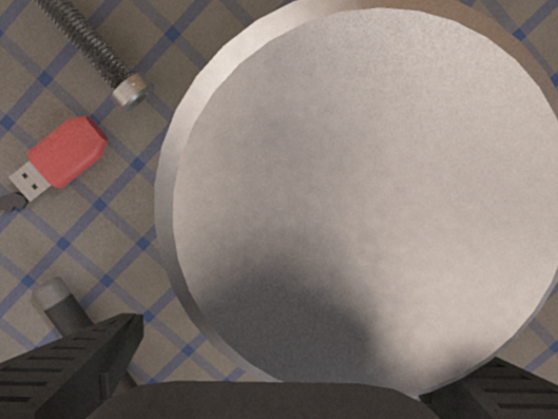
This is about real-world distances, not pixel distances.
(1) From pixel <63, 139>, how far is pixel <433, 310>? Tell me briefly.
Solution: Looks like 14.7 centimetres.
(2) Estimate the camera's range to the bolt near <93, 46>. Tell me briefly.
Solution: That's 16.3 centimetres.
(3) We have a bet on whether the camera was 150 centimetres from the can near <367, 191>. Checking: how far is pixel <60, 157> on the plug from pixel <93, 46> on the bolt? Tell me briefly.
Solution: 4.2 centimetres
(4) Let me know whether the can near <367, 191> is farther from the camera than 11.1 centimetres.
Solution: No.
